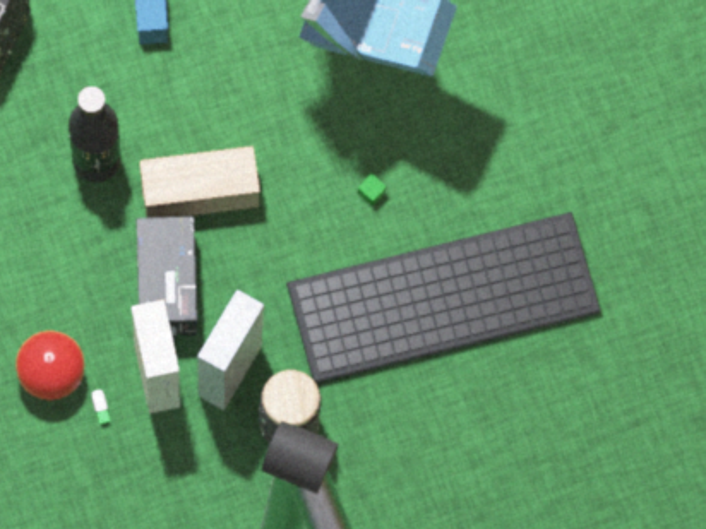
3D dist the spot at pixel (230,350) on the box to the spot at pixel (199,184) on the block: 27 cm.
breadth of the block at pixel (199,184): 7 cm.
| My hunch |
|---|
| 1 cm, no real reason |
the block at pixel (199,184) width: 7 cm.
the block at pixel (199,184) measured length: 14 cm.
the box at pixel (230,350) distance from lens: 487 cm.
